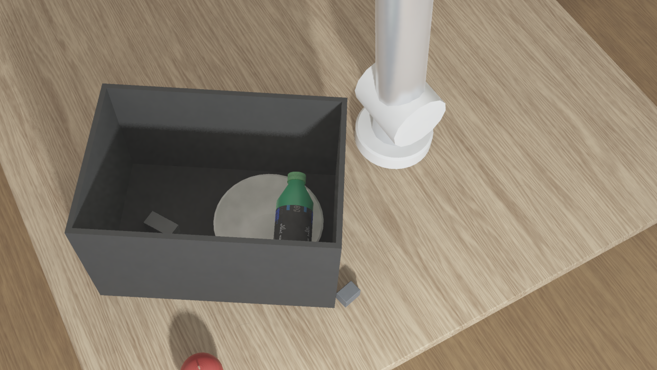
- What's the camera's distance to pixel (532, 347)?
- about 185.2 cm
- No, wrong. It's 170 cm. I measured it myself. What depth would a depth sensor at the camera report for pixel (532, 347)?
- 170 cm
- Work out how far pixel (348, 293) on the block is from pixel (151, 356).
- about 29.6 cm
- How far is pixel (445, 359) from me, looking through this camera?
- about 167.7 cm
